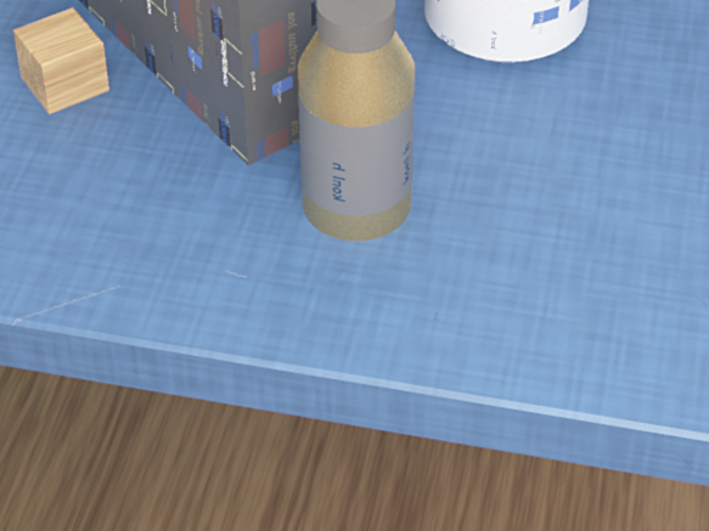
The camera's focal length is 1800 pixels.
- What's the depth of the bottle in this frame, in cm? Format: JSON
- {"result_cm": 68.9}
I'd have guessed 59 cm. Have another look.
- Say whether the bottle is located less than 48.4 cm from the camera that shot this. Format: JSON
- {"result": false}
